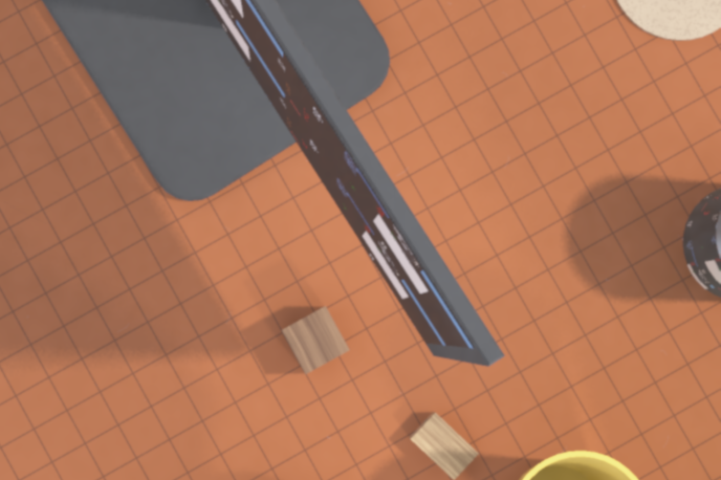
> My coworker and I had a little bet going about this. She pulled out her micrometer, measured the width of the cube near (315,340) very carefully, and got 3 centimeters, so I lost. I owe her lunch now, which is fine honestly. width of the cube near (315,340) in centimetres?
3
